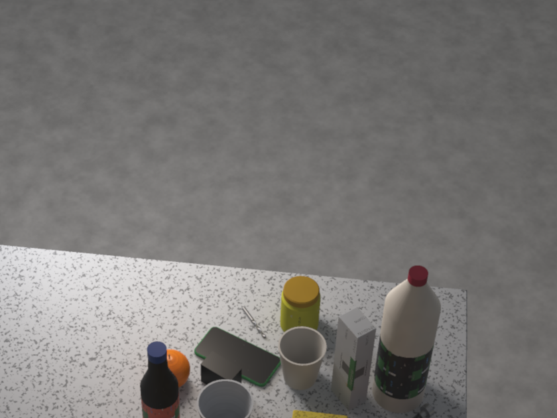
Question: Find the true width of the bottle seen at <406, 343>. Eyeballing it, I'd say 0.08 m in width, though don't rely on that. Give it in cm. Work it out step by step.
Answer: Depth ≈ 204.0 cm
Opposite edges: (380, 335), (433, 343)
Size in the image = √((433 − 380)² + (343 − 335)²) = 54 px
Focal length ≈ 1290 px
Real size = depth × size in the image ÷ focal length = 204.0 × 54 ÷ 1290 = 8.5 cm
